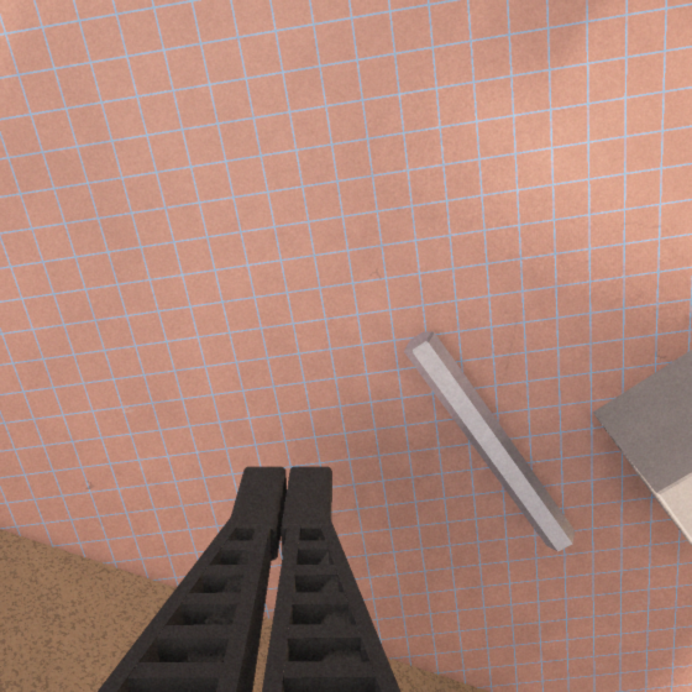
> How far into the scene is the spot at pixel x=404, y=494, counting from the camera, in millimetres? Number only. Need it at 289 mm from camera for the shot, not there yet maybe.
172
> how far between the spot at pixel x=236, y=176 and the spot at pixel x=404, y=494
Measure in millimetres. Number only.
95
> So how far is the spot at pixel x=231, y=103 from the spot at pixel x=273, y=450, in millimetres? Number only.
87
